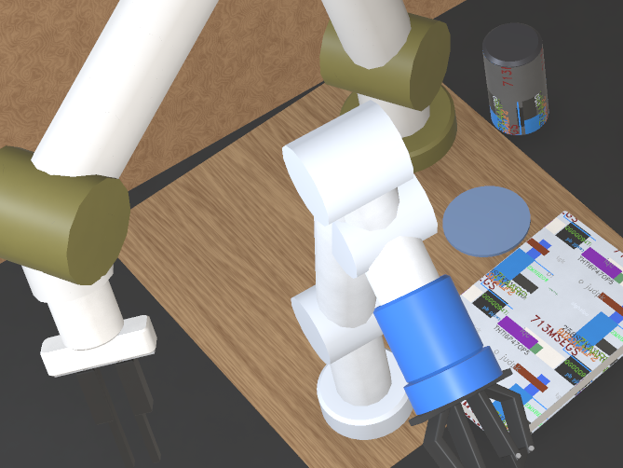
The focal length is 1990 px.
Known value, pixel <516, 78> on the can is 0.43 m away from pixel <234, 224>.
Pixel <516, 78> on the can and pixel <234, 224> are 0.43 m apart.
